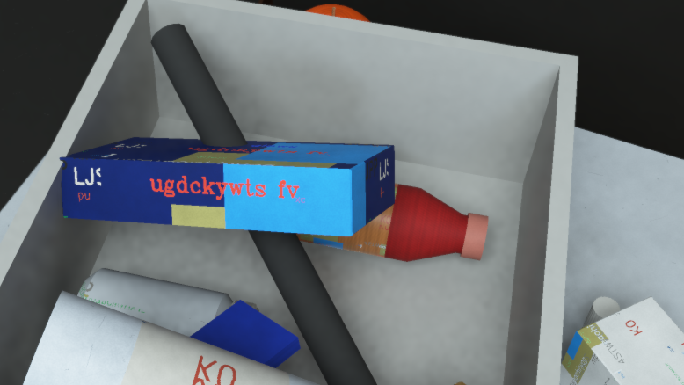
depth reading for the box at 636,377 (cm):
58
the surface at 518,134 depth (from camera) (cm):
70.4
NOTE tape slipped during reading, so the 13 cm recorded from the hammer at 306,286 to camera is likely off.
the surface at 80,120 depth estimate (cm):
59.3
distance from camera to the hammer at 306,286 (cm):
57.1
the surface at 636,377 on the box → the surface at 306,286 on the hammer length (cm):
19.4
